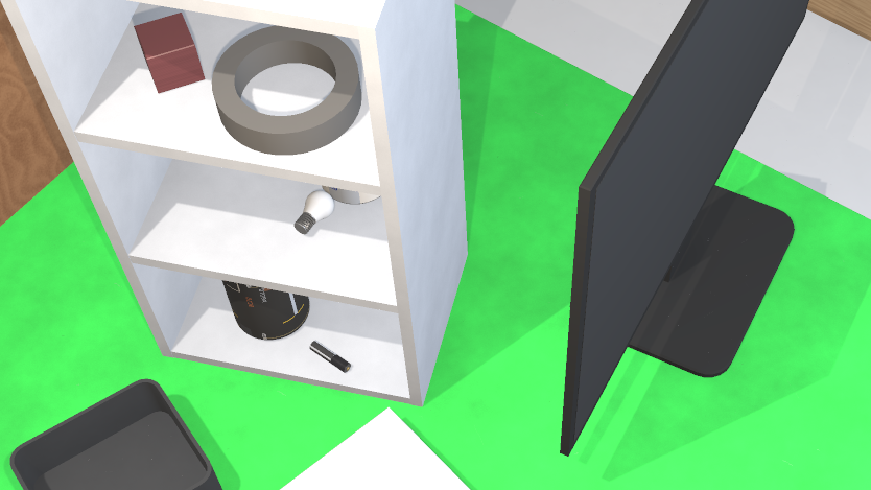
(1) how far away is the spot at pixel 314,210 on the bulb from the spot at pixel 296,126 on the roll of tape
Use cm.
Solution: 16.9
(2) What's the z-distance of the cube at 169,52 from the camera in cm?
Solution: 95.1
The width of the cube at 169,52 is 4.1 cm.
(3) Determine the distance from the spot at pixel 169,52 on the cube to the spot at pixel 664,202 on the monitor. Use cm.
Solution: 43.1
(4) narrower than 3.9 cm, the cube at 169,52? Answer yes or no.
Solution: No.
